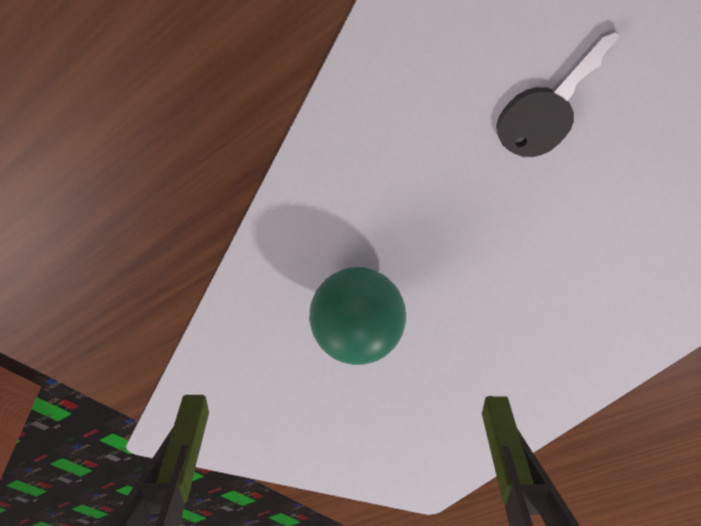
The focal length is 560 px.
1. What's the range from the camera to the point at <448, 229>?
0.223 m from the camera.
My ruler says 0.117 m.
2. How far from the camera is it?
No need to estimate: it's 0.117 m.
